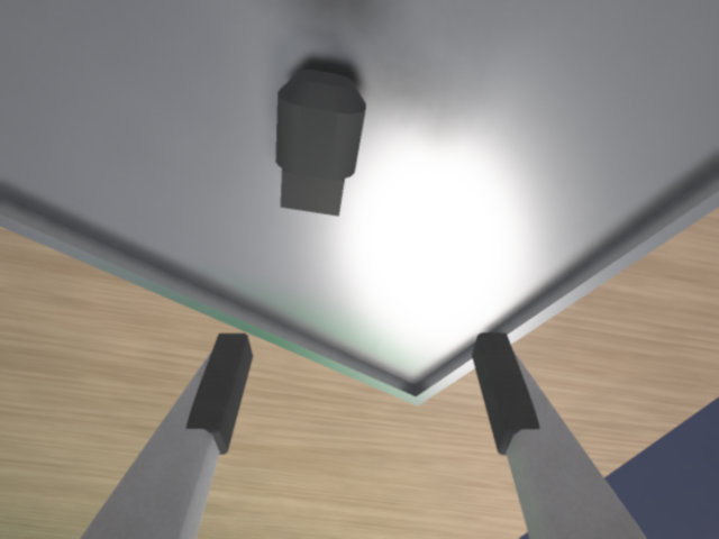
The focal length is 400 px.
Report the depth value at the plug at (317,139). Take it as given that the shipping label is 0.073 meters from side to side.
0.121 meters
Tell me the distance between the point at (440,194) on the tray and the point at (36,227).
0.16 meters
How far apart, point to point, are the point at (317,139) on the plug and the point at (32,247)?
0.149 meters
